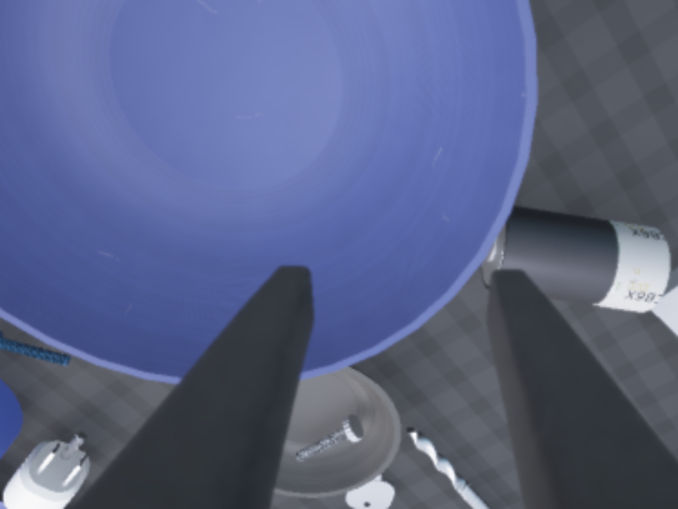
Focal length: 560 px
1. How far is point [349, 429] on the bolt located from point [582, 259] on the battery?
13.2 cm
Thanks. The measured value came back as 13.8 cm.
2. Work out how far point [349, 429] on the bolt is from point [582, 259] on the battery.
13.8 cm
